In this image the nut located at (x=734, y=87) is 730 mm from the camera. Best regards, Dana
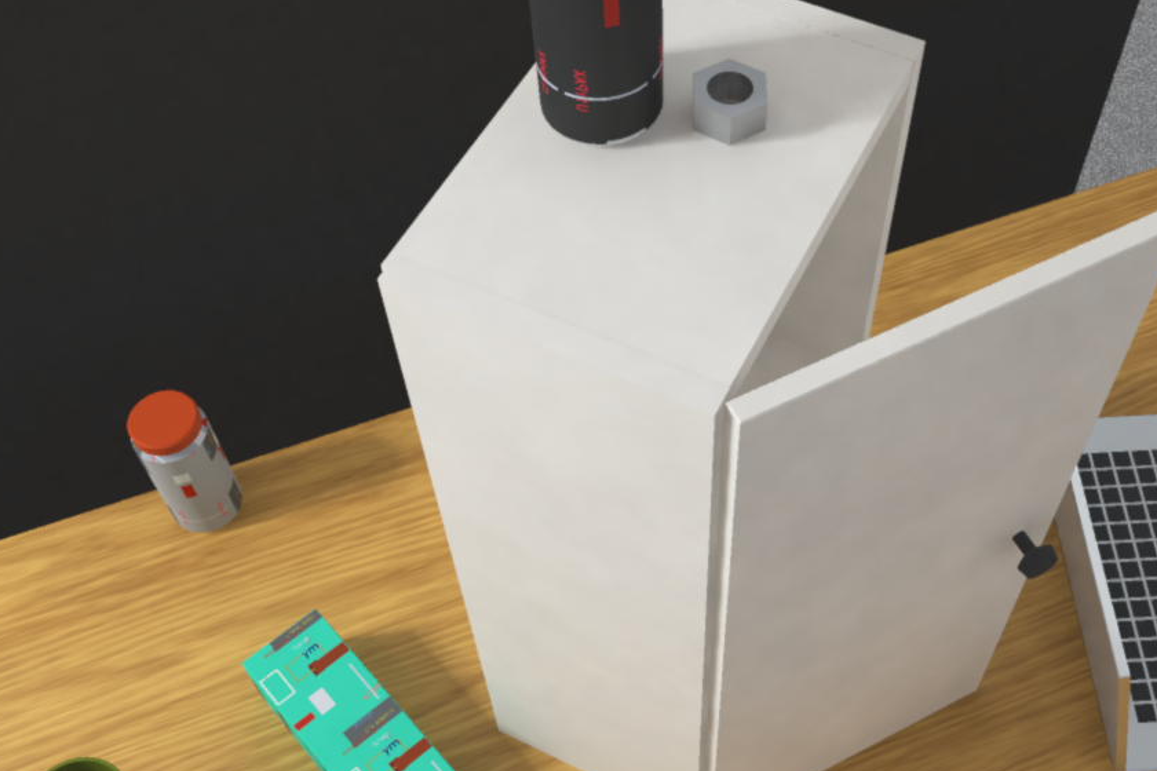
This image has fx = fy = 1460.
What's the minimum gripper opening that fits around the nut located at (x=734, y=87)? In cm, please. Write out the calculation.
Distance from the camera = 73.0 cm (as stated)
Edges: (693, 101), (766, 101)
Size in pixels = 766 − 693 = 73 px
Physical size = distance from the camera × size in pixels ÷ focal length = 73.0 × 73 ÷ 1460 = 3.6 cm
